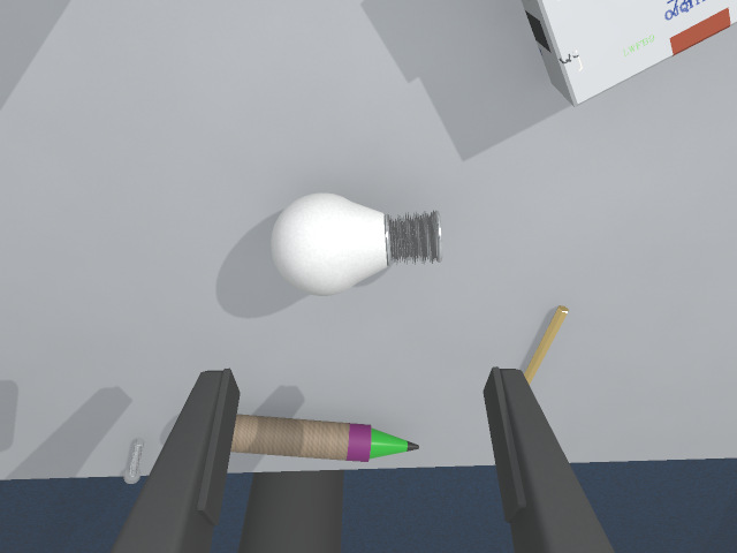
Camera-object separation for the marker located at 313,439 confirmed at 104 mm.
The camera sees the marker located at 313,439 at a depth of 104 mm.
